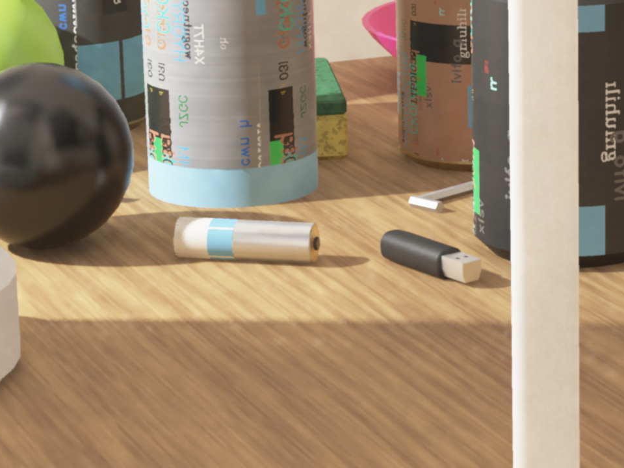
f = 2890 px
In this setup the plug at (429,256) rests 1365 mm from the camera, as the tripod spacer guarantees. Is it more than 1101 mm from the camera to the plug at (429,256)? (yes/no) yes
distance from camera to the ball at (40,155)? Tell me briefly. It's 1388 mm away.
